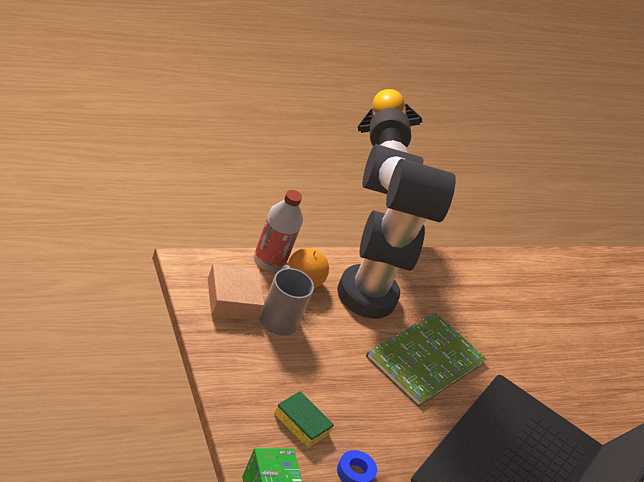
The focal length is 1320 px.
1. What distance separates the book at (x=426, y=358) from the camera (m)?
2.41m.
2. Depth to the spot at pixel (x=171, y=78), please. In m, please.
3.83m.
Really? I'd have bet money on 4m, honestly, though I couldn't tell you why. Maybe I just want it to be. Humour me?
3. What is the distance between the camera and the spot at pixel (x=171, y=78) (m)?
3.83m.
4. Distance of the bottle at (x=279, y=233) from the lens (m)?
2.41m.
